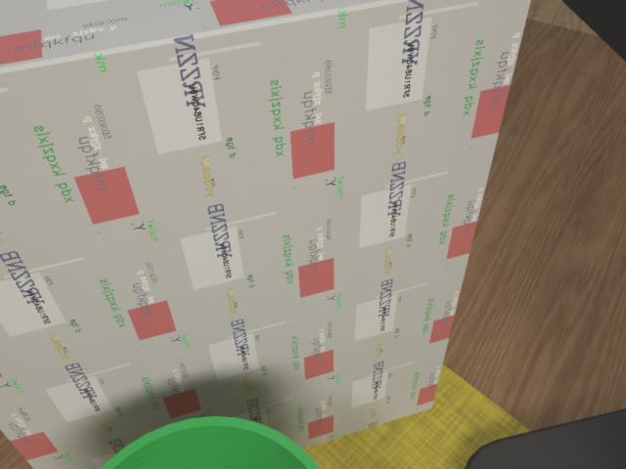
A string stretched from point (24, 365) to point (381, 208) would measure 11.5cm.
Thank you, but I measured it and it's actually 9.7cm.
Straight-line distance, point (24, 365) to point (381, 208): 9.7cm.
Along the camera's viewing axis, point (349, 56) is 12.2cm out.
